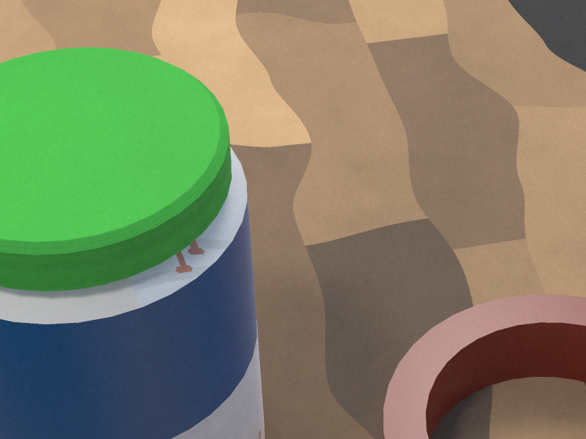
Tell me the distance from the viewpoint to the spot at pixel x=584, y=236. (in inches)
18.4 in
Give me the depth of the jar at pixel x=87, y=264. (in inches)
11.9 in
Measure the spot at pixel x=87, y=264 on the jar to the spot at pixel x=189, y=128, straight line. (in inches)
1.8 in
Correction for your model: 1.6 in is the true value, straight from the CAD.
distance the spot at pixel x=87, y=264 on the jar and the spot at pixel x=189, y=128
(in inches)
1.6 in
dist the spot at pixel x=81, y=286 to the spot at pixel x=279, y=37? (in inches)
9.9 in
